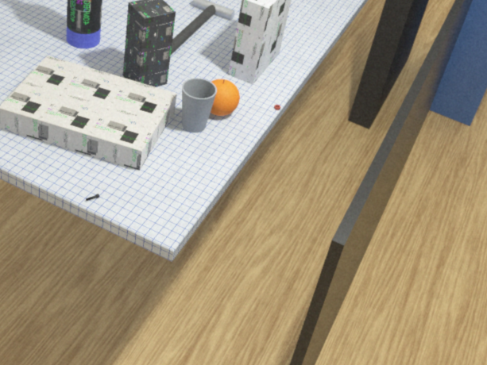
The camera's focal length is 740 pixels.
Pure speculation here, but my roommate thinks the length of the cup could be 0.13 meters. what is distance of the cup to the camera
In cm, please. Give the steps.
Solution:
Real size: about 11.1 cm
Edge pixels: (199, 78), (199, 132)
Size in pixels = 132 - 78 = 54 px
Depth = focal length * real size / size in pixels = 740 * 11.1 / 54 = 152.1 cm
